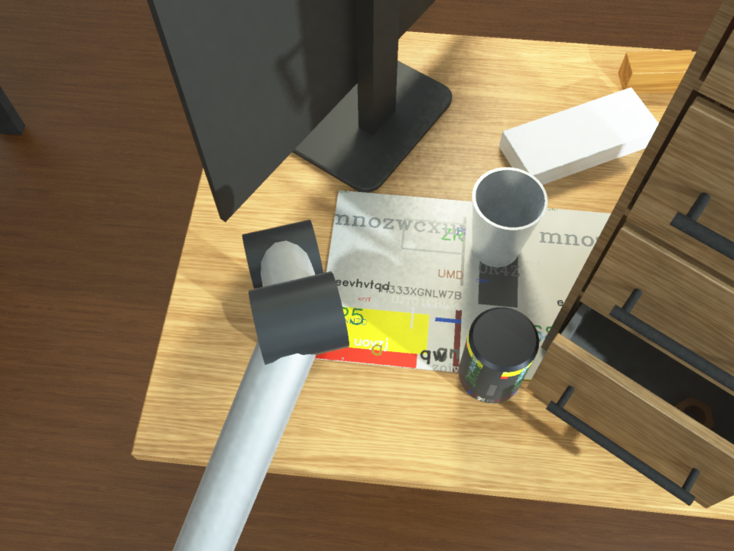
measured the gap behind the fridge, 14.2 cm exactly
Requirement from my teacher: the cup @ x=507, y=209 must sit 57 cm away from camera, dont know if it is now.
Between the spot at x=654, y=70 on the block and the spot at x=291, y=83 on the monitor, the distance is 53.9 cm.
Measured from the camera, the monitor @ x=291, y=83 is 81.8 cm away.
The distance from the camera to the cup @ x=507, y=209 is 92.8 cm.
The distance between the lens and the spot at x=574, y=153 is 98.2 cm.
